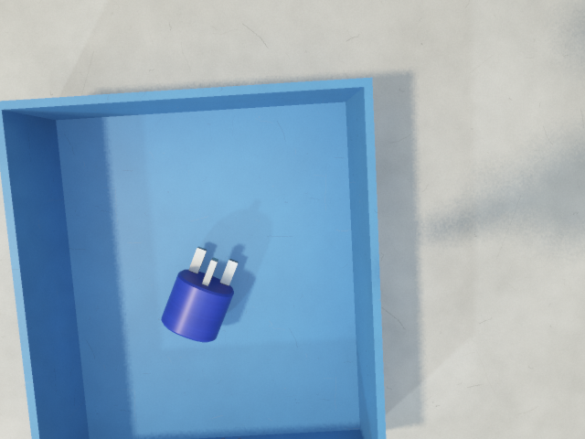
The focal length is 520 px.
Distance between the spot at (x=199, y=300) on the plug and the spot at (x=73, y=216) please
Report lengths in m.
I'd say 0.108 metres.
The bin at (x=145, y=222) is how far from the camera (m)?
The bin at (x=145, y=222) sits about 0.342 metres away.
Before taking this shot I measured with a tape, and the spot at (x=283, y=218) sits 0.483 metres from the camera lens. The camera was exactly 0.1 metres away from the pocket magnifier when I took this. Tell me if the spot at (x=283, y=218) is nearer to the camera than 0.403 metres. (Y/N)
N
